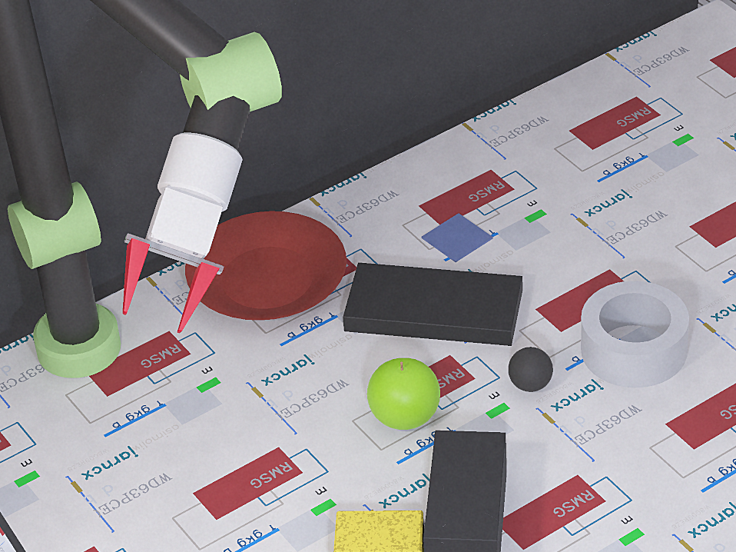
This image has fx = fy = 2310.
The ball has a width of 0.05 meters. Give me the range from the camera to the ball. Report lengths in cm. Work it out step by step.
Actual size = 5.0 cm (given)
Edge pixels: (514, 353), (545, 384)
Size in the image = √((545 − 514)² + (384 − 353)²) = 44 px
Depth = focal length × actual size ÷ size in the image = 2310 × 5.0 ÷ 44 = 262.5 cm
